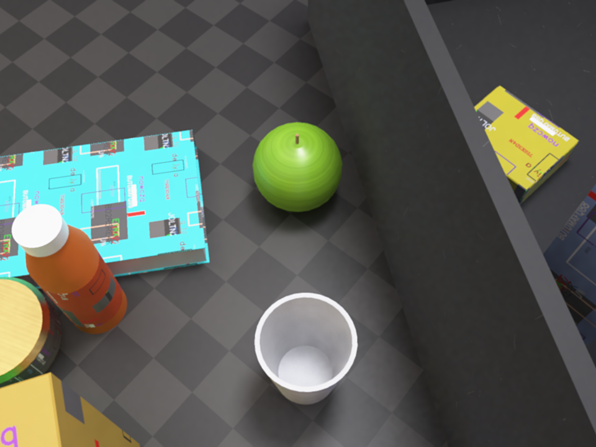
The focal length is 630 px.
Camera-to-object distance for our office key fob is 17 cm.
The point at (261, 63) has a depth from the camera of 63 cm.
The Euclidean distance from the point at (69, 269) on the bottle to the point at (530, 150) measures 38 cm.
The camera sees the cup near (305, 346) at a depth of 48 cm.
